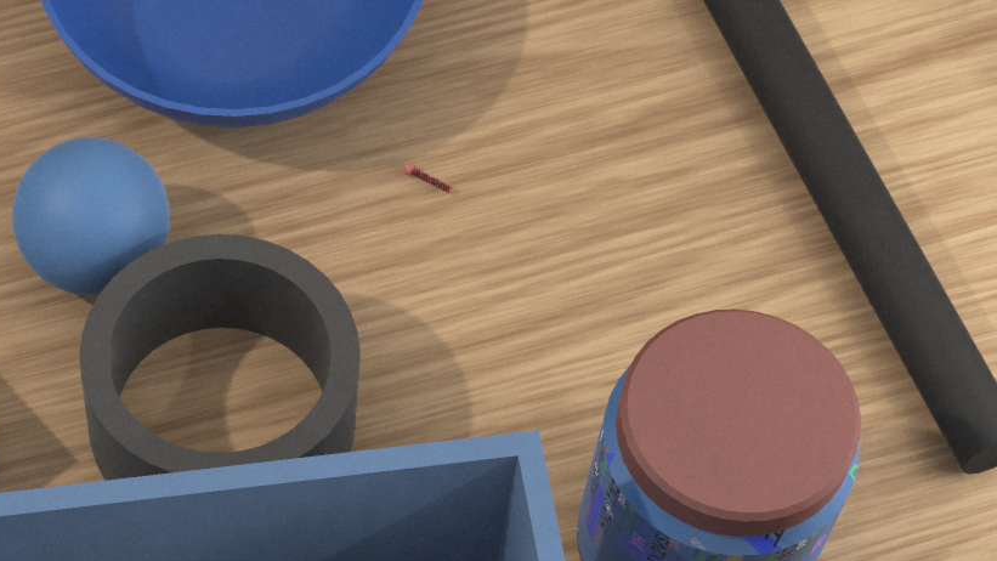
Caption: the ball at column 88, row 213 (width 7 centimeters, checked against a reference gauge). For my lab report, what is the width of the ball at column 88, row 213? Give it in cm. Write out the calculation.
Real size ≈ 7.0 cm (given)
So the width is 7.0 cm.
